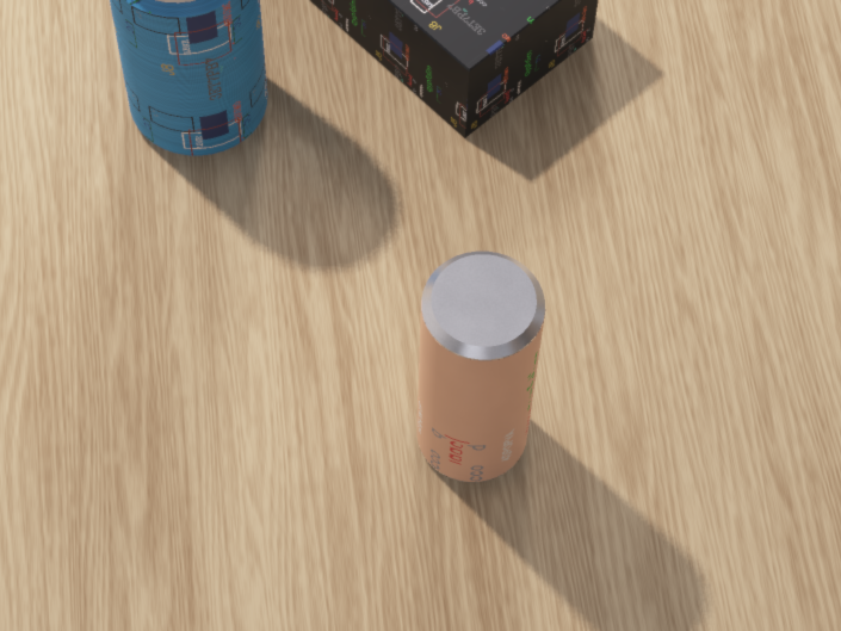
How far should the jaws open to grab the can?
In reality, the can is 5.1 cm wide.
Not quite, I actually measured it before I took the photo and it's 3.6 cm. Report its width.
In reality, the can is 3.6 cm wide.
